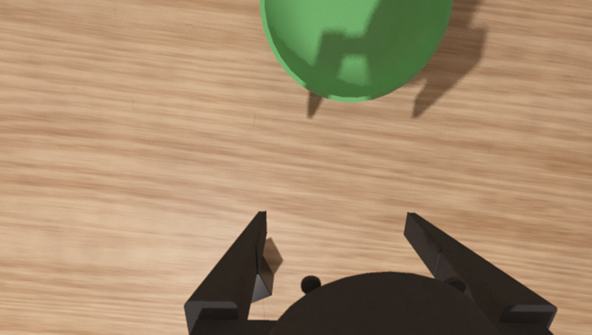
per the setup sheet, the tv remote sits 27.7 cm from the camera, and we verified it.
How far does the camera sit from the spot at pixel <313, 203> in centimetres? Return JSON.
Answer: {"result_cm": 20.5}
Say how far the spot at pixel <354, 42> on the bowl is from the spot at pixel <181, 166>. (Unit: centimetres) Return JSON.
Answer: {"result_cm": 16.3}
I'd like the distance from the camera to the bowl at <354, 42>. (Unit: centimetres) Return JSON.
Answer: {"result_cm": 17.1}
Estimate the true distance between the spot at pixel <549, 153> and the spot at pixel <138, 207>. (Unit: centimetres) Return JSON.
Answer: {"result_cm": 34.4}
